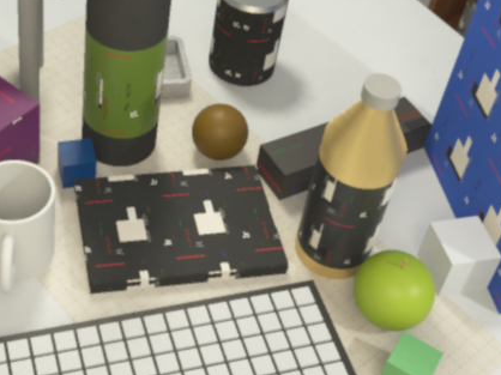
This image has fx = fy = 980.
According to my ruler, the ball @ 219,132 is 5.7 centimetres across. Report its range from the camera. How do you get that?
True span = 5.7 cm (as stated)
Edge pixels: (194, 144), (245, 119)
Span in pixels = sqrt((245 - 194)^2 + (144 - 119)^2) = 57 px
Depth = focal length * true span / span in pixels = 980 * 5.7 / 57 = 98.0 cm
